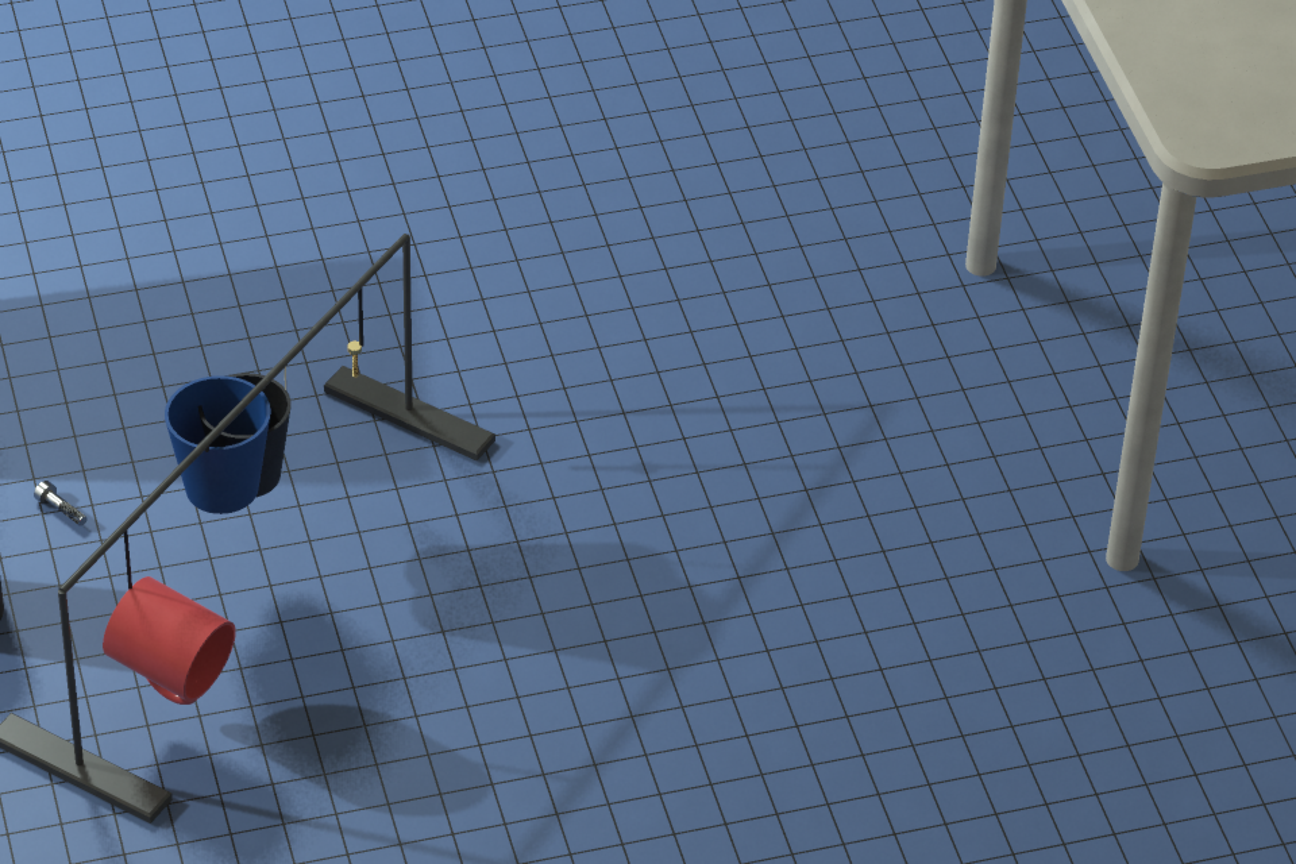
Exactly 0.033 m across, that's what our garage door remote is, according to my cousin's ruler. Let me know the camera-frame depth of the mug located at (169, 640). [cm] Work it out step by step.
True size ≈ 7.0 cm
Opposite edges: (146, 678), (190, 600)
Size in the image = √((190 - 146)² + (678 - 600)²) = 90 px
Focal length ≈ 4240 px
Distance = focal length × true size / size in the image = 4240 × 7.0 / 90 = 329.8 cm
